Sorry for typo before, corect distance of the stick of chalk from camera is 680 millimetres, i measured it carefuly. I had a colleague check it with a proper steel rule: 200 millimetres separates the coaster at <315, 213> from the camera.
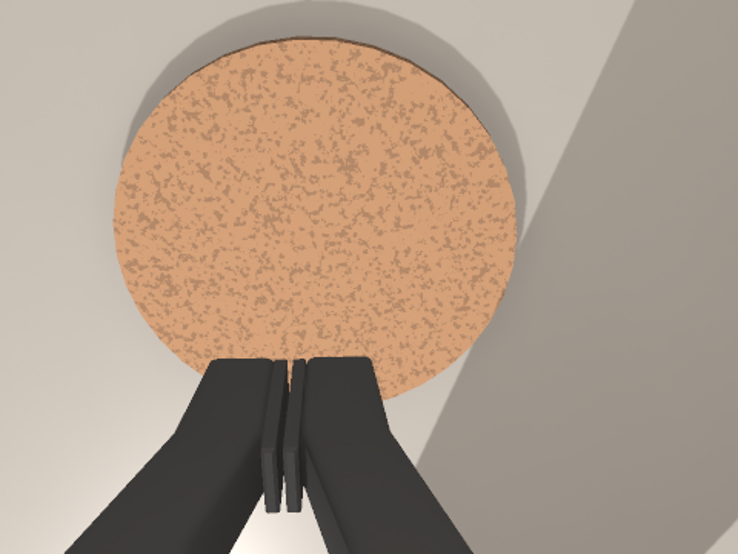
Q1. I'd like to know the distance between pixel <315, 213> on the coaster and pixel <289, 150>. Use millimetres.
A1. 17

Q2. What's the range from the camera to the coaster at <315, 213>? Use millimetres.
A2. 200

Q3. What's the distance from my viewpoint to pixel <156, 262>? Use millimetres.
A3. 206

